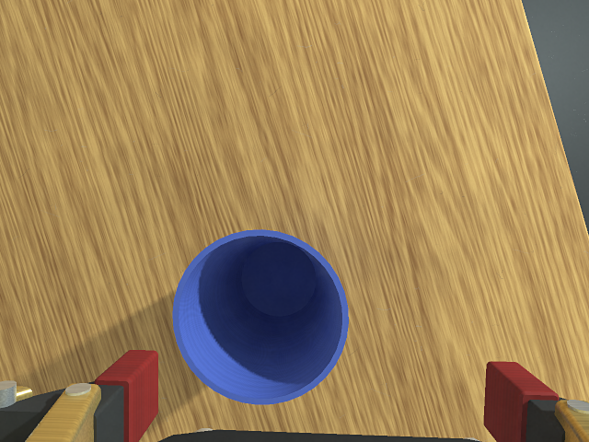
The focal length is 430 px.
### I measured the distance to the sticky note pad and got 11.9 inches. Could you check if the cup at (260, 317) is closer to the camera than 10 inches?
No

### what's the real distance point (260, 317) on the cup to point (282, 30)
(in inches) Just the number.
8.1

